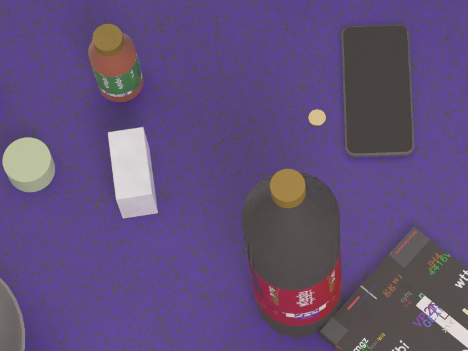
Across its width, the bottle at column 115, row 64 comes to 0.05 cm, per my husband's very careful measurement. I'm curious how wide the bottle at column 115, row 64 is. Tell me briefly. 0.05 cm can't be right. It looks like about 0.05 meters.
